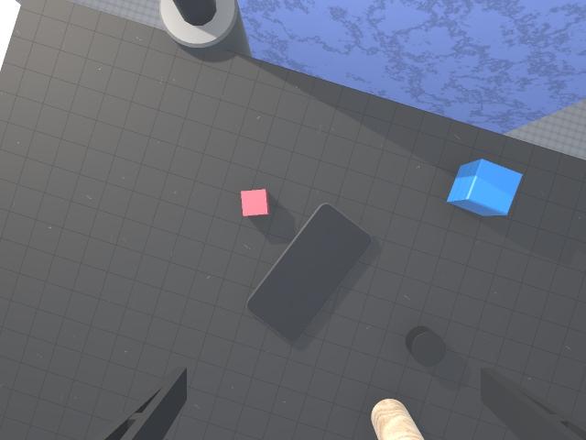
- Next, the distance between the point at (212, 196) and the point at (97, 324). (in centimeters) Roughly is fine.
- 20 centimeters
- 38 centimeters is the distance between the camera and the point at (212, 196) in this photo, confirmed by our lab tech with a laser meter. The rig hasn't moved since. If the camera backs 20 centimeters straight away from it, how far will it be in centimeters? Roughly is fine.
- 58 centimeters
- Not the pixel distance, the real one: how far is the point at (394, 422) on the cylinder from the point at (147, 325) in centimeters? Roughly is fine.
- 30 centimeters
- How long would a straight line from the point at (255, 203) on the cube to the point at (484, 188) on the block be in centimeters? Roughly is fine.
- 25 centimeters
